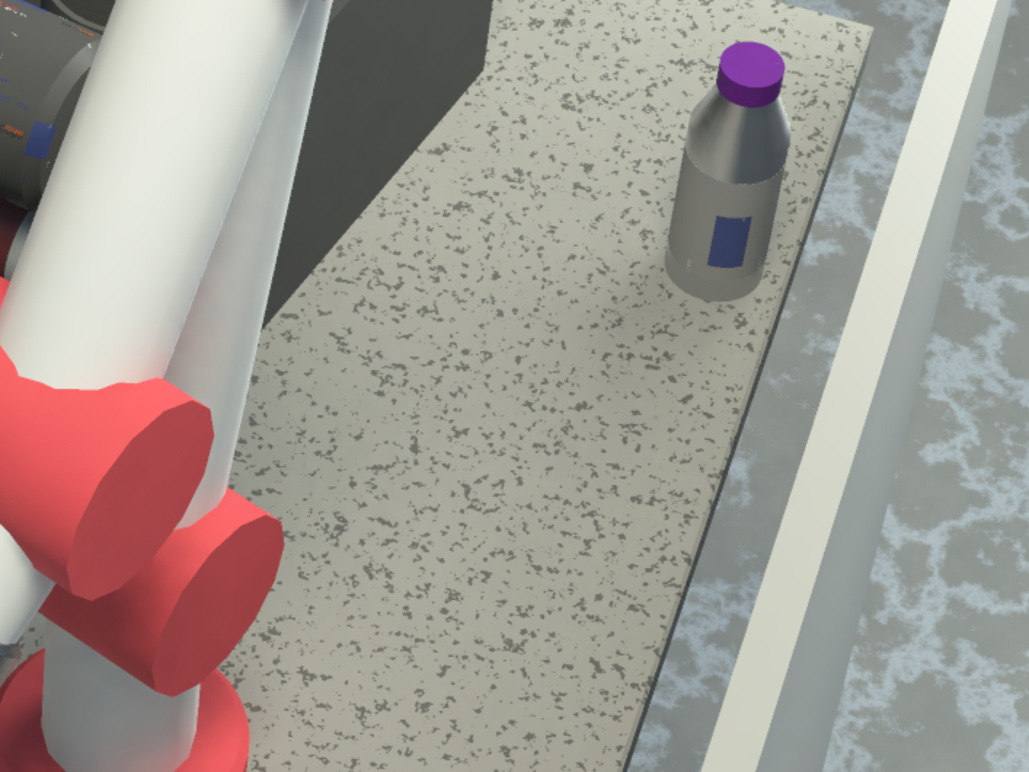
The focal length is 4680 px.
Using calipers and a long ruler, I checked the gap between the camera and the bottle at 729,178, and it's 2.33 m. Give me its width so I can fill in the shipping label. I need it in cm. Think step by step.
Distance from the camera = 233.0 cm (from the question)
Endpoints: (681, 161), (781, 181)
Span in the image = sqrt((781 - 681)^2 + (181 - 161)^2) = 102 px
Actual span = distance from the camera * span in the image / focal length = 233.0 * 102 / 4680 = 5.1 cm
